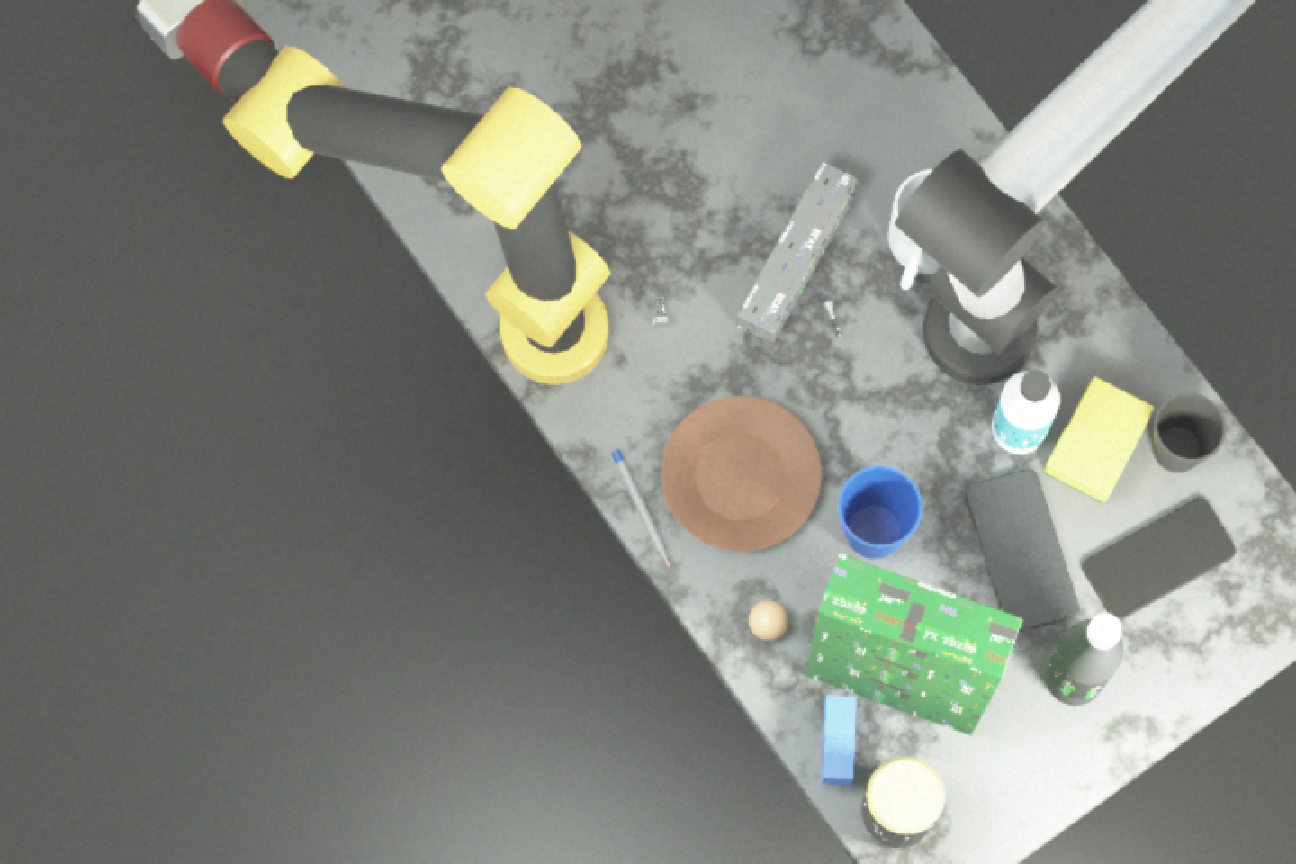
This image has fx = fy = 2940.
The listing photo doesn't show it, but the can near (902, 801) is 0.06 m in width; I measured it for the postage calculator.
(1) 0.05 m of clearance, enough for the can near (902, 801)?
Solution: no
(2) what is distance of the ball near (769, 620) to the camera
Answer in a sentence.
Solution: The z-distance from the camera to the ball near (769, 620) is 2.45 m.
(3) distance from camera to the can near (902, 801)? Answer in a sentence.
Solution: Along the camera's viewing axis, the can near (902, 801) is 2.35 m out.
